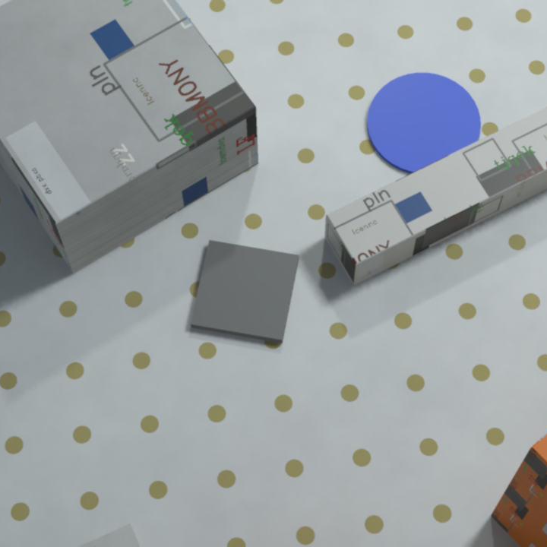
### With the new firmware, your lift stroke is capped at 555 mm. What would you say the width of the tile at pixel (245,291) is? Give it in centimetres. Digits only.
6.6

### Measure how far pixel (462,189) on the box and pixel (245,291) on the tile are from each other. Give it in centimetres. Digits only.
17.2

